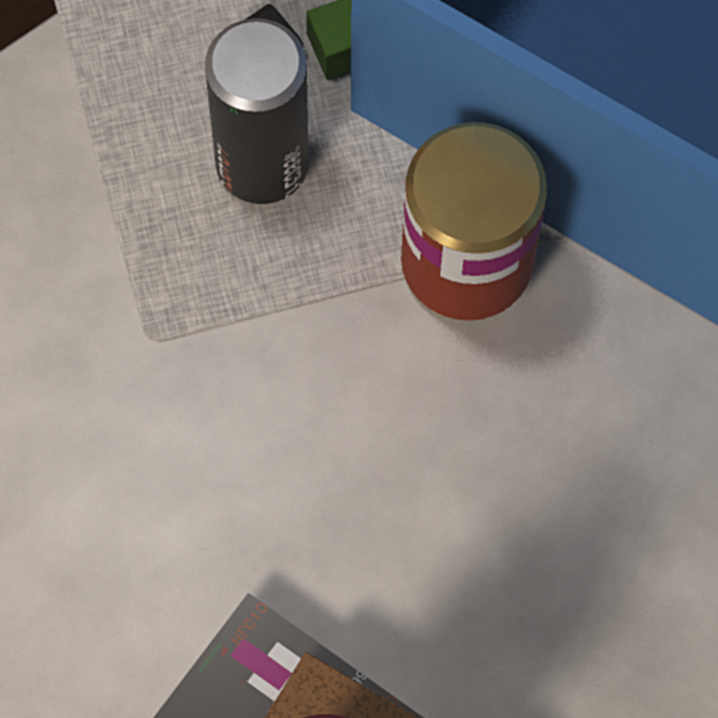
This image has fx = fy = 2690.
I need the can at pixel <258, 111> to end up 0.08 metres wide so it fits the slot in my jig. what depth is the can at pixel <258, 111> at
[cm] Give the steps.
Actual size ≈ 5.2 cm
Endpoints: (210, 112), (307, 109)
Apparent size = √((307 - 210)² + (112 - 109)²) = 97 px
Distance = focal length · actual size / apparent size = 2690 · 5.2 / 97 = 144.2 cm
